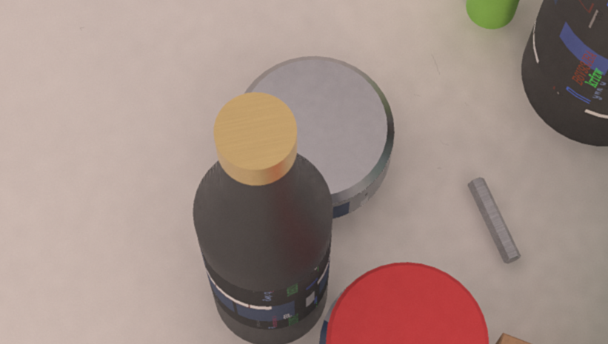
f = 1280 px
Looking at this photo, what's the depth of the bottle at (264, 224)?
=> Estimated at 20in.
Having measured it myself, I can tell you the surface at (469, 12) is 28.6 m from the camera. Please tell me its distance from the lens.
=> 28.6 m can't be right. It looks like about 28.6in.
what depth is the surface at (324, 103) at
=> About 26.5in from the camera.
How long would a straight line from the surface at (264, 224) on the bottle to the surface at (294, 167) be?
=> I get 1.4in.
